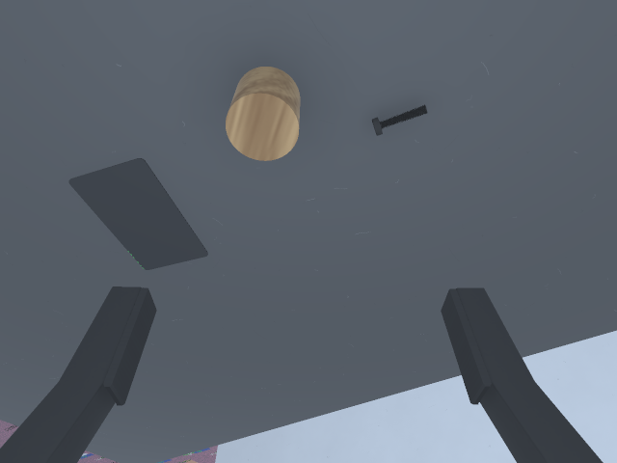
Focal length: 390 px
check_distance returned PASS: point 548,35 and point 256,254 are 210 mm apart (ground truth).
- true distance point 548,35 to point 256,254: 210 mm.
